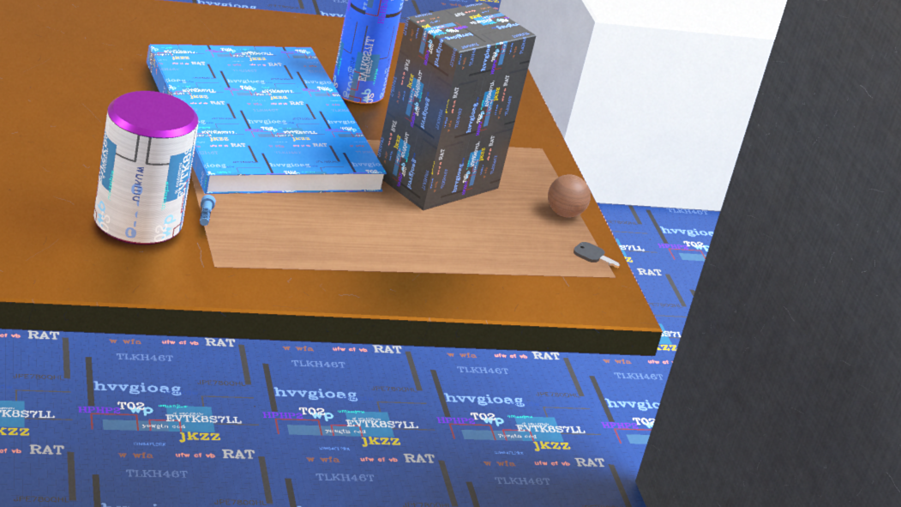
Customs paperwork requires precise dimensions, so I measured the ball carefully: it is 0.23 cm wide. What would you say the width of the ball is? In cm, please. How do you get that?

0.23 cm can't be right, so I'll go by the picture.
Distance from the camera ≈ 169.2 cm
Edge pixels: (554, 181), (584, 210)
Span in the image = sqrt((584 - 554)^2 + (210 - 181)^2) = 42 px
Focal length ≈ 1830 px
Physical span = distance from the camera * span in the image / focal length = 169.2 * 42 / 1830 = 3.9 cm
